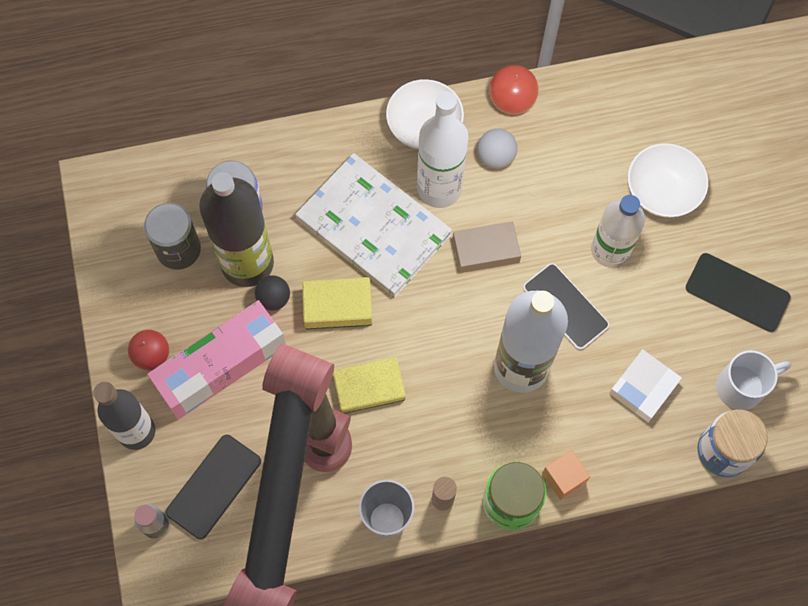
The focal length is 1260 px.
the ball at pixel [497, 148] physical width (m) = 0.07
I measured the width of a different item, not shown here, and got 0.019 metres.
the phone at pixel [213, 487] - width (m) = 0.07
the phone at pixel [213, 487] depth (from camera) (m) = 1.93
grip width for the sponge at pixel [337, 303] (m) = 0.08
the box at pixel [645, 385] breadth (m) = 0.07
